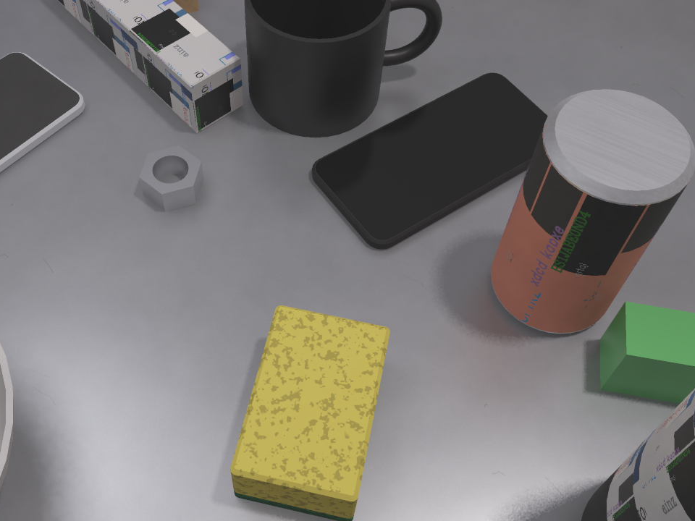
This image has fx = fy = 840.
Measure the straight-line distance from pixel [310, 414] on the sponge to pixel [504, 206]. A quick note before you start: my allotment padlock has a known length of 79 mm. approx. 190 mm
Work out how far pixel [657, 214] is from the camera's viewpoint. approx. 370 mm
